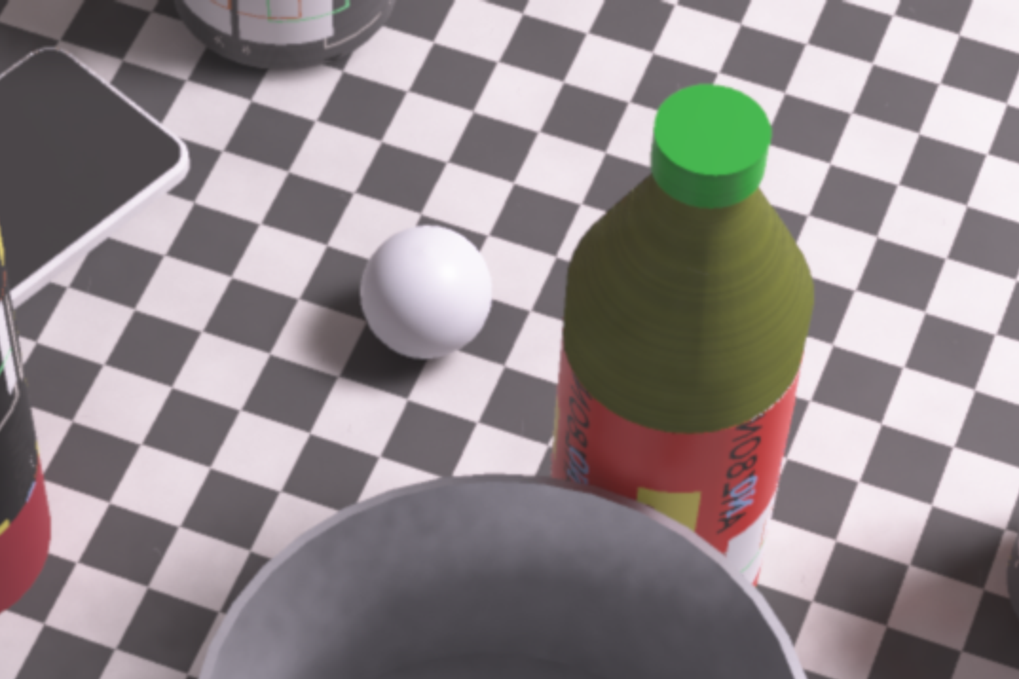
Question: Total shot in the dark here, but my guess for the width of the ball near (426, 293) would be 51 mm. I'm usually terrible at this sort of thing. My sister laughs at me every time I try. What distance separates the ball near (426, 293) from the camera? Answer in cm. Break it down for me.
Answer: Physical size: about 4.2 cm
Edges: (361, 292), (490, 292)
Size in pixels = 490 - 361 = 129 px
Focal length: about 2960 px
Distance = focal length * physical size / size in pixels = 2960 * 4.2 / 129 = 96.4 cm
